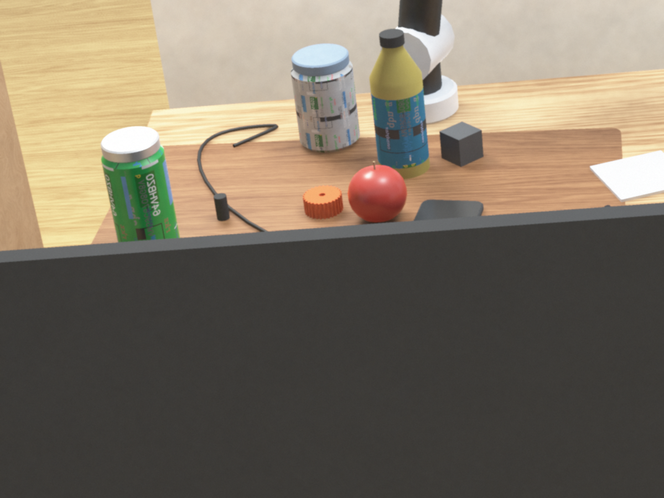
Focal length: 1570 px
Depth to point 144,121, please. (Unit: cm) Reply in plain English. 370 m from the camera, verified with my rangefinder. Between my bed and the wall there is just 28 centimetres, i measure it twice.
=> About 368 centimetres, going by the photo. Is 370 m a typo?
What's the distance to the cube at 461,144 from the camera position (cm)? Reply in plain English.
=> 194 centimetres from the camera.
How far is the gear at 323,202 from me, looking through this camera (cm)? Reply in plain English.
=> Approximately 186 centimetres.
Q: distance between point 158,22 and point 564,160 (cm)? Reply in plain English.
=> It comes to 70 centimetres.
